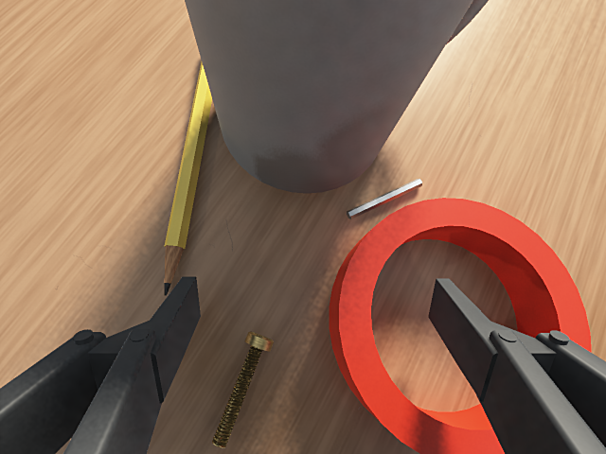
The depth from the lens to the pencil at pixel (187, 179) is 15 centimeters.
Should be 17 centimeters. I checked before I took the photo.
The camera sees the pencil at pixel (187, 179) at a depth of 17 centimeters.
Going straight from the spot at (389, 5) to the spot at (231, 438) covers 17 centimeters.
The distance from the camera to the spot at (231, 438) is 15 centimeters.
